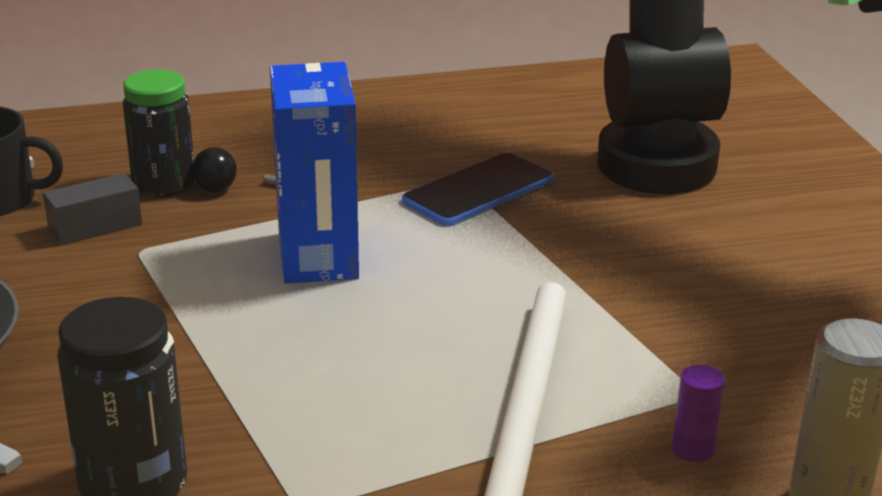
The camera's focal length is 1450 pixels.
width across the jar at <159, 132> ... 0.06m
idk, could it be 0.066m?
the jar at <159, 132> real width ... 0.06m
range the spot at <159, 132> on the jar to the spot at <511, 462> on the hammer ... 0.533m
